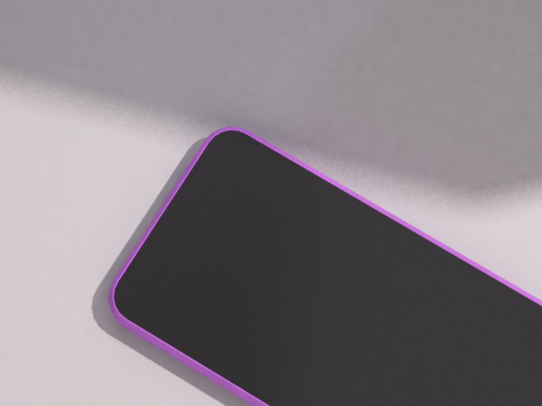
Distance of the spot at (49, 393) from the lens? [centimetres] Estimated at 47.5 centimeters.
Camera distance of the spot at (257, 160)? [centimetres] The camera is 48.8 centimeters from the spot at (257, 160).
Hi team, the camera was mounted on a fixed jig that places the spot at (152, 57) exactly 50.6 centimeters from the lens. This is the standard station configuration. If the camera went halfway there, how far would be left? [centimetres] That would be 25.3 centimeters.
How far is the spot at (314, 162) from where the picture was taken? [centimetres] 49.7 centimeters.
